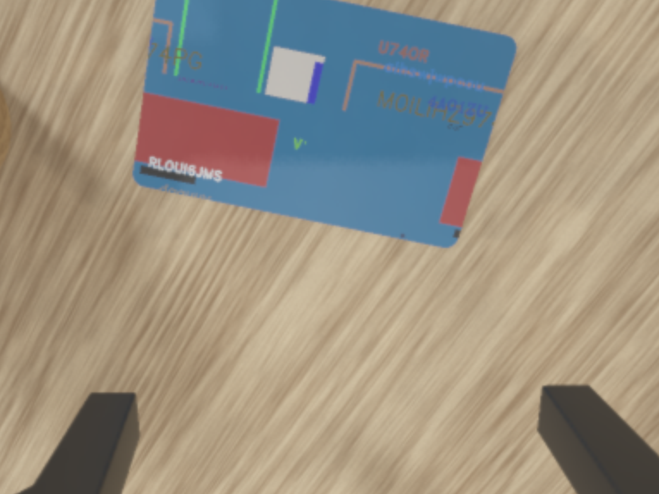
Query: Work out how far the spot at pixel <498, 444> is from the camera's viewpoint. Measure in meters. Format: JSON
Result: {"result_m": 0.215}
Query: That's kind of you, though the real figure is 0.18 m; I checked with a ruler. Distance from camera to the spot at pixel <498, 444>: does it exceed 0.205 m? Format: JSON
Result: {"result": false}
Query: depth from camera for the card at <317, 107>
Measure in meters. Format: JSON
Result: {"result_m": 0.151}
